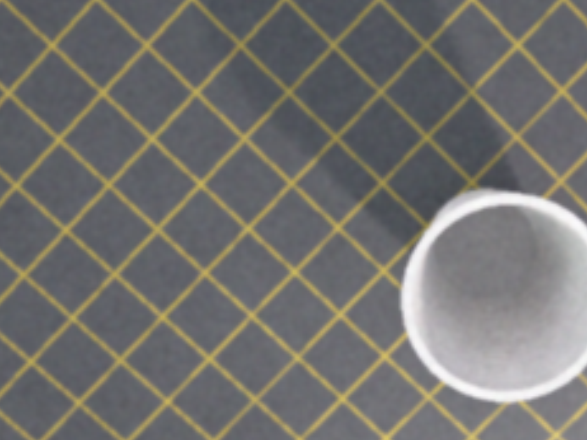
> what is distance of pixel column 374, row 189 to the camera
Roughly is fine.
approx. 0.48 m
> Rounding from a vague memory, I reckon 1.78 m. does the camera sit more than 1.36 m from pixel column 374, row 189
no
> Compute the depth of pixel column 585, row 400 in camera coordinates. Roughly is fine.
approx. 0.48 m
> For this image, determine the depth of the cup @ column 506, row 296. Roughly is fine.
approx. 0.47 m
